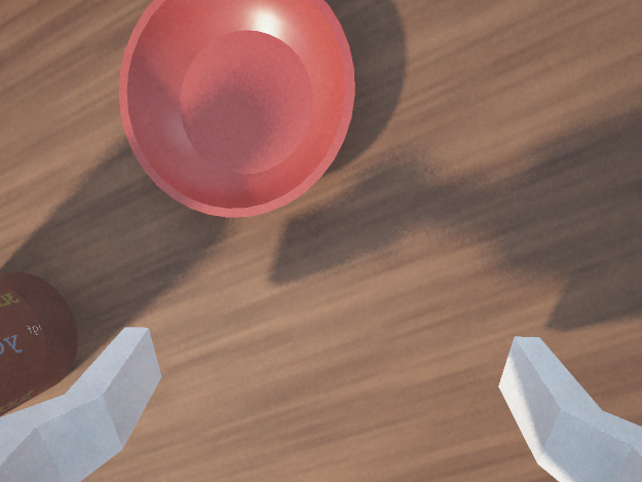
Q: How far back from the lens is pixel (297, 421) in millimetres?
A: ~143 mm
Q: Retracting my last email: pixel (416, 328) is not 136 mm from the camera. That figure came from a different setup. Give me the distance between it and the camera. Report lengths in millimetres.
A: ~132 mm
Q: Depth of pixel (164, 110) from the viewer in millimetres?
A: ~132 mm
